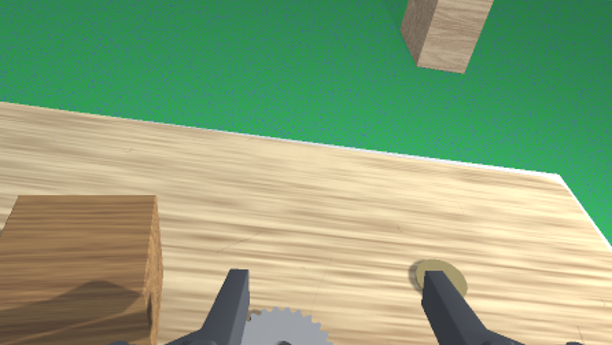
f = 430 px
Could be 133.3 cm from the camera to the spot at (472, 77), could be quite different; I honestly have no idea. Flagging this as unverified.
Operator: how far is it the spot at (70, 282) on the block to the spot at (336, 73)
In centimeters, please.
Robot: roughly 190.8 cm
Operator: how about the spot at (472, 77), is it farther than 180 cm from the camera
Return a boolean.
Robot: true
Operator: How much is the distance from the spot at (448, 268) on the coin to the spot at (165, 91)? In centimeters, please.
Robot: roughly 155 cm
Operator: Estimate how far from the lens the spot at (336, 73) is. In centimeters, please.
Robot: roughly 196.5 cm
